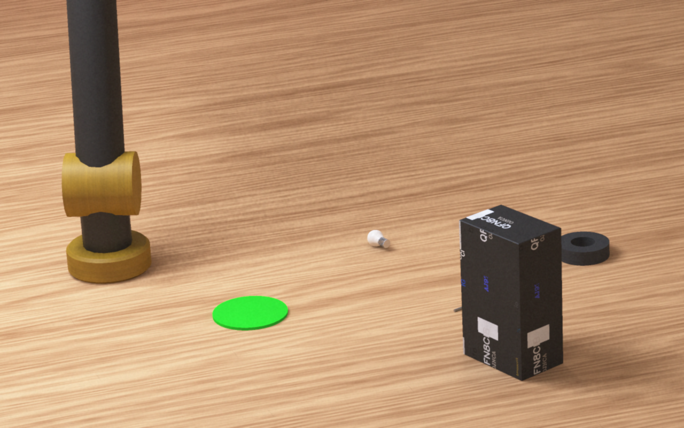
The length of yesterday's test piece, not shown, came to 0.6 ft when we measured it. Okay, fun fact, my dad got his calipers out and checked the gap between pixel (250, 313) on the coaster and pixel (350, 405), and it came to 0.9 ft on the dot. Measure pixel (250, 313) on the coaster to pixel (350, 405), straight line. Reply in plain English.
The segment joining pixel (250, 313) on the coaster and pixel (350, 405) has a length of 0.9 ft.
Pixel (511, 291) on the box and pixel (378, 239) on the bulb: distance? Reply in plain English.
The distance from pixel (511, 291) on the box to pixel (378, 239) on the bulb is 1.4 ft.
